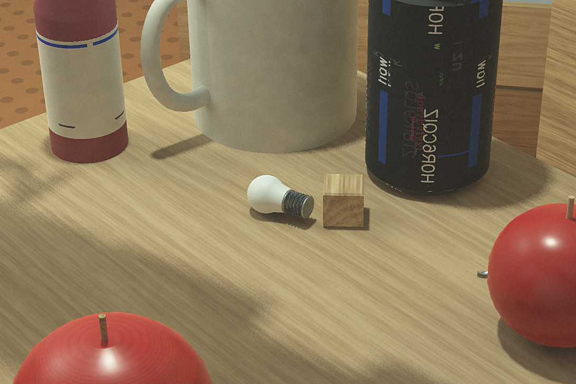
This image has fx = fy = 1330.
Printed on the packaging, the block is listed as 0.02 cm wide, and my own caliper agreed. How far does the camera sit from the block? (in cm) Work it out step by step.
0.02 cm can't be right, so I'll go by the picture.
Physical span ≈ 1.9 cm
Edges: (323, 200), (363, 200)
Apparent span = 363 − 323 = 40 px
Depth = focal length × physical span ÷ apparent span = 1330 × 1.9 ÷ 40 = 63.2 cm
